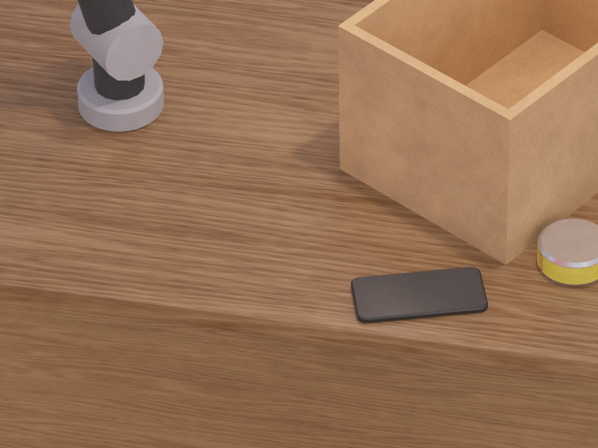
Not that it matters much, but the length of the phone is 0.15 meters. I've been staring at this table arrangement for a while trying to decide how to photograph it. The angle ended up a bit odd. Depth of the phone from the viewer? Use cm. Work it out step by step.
Physical span = 15.0 cm, as given
Opposite edges: (354, 301), (483, 288)
Span in the image = √((483 - 354)² + (301 - 288)²) = 130 px
Focal length ≈ 3350 px
Depth = focal length · physical span / span in the image = 3350 · 15.0 / 130 = 386.5 cm
